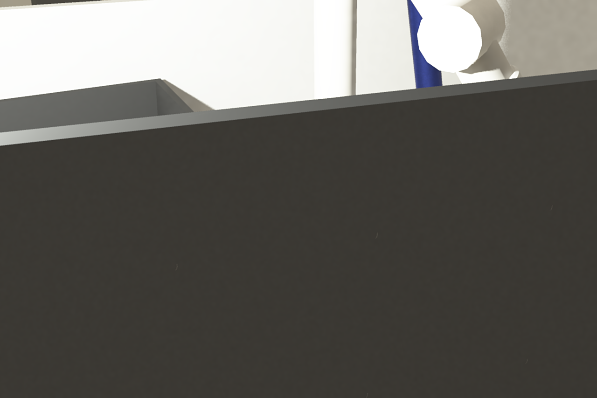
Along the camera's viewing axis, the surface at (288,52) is 1664 mm out.
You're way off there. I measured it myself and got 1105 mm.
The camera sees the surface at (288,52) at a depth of 1105 mm.
